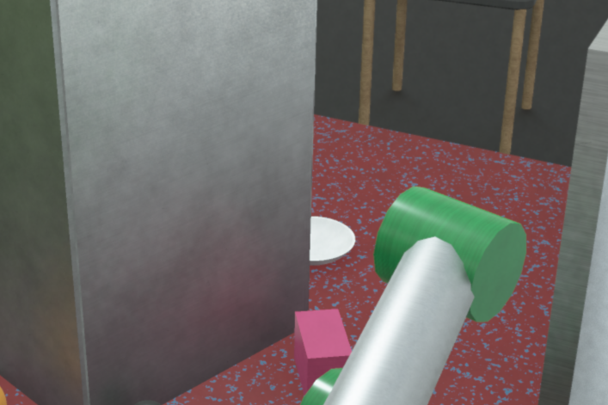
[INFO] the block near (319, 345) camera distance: 135 cm
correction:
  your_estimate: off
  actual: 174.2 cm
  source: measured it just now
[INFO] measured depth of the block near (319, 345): 174.2 cm
